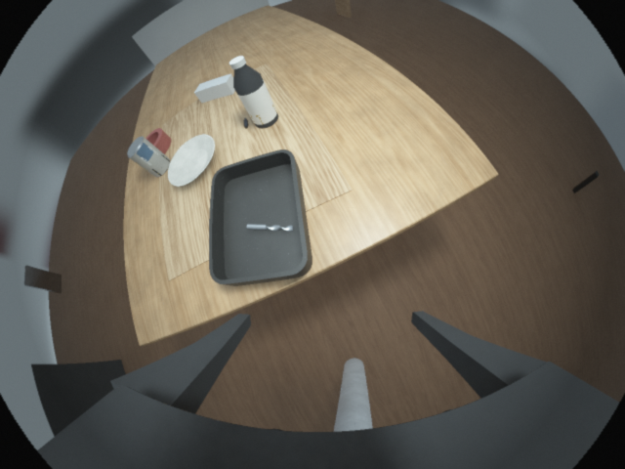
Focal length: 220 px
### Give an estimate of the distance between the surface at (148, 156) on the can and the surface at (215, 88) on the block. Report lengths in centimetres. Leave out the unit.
28.7

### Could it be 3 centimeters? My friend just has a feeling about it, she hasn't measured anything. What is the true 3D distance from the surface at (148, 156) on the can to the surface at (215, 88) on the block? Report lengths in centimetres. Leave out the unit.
28.7

